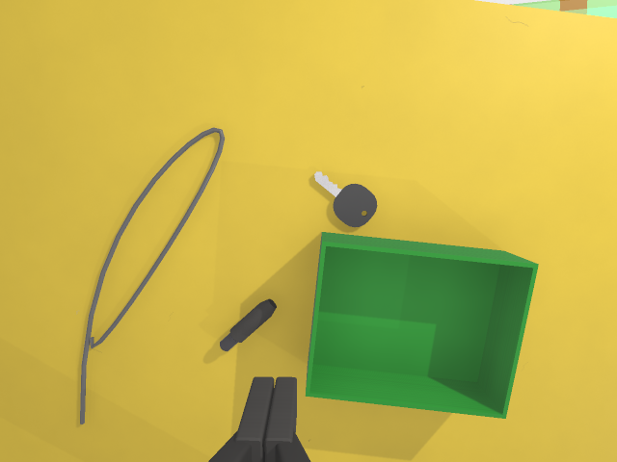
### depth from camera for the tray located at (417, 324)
24.3 cm.

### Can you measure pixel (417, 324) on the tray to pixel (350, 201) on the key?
10.2 cm.

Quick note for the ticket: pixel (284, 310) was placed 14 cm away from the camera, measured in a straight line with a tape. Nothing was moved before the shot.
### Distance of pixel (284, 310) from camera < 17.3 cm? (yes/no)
Yes.

